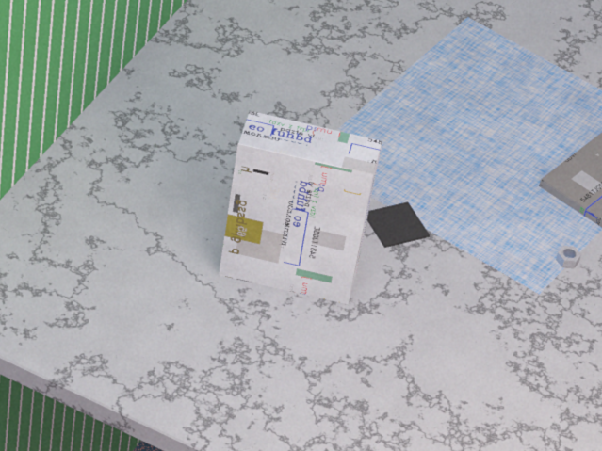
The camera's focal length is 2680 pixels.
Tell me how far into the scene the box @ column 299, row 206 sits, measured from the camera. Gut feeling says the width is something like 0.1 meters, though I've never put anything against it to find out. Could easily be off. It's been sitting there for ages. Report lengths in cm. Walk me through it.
True size ≈ 16.0 cm
Edge pixels: (231, 192), (366, 222)
Size in the image = √((366 - 231)² + (222 - 192)²) = 138 px
Distance from the camera = focal length × true size / size in the image = 2680 × 16.0 / 138 = 310.7 cm
